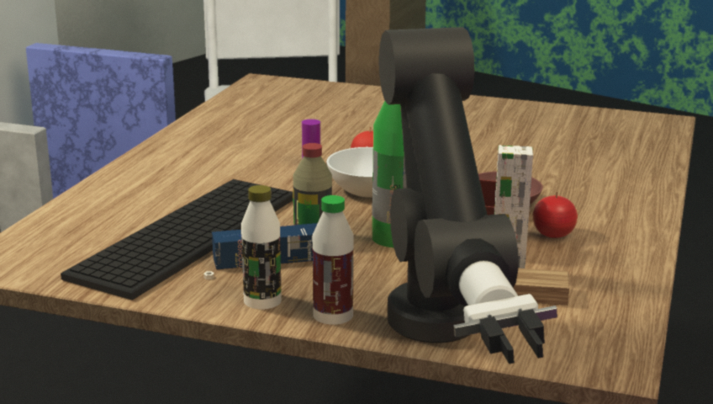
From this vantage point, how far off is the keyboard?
The distance between the lens and the keyboard is 1.67 metres.
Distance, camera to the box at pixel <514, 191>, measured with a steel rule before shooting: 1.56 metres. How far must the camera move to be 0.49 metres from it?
That comes to 1.07 metres.
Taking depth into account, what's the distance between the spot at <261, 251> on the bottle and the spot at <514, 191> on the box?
From the spot at <261, 251> on the bottle to the spot at <514, 191> on the box it is 0.37 metres.
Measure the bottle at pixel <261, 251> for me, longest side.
The true length of the bottle at pixel <261, 251>, not its pixel size, is 0.17 metres.
